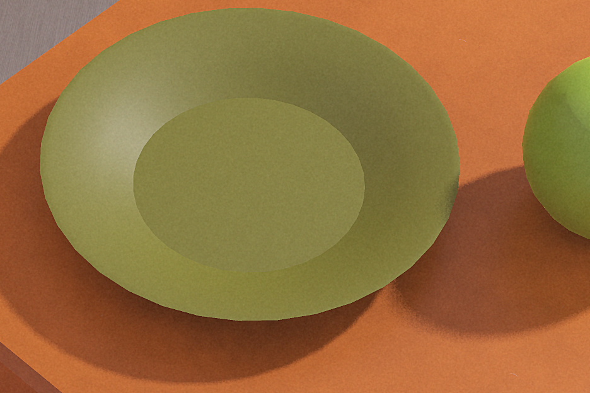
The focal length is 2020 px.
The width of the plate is 16 cm.
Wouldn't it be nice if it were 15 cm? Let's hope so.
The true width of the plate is 16 cm.
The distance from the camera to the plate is 77 cm.
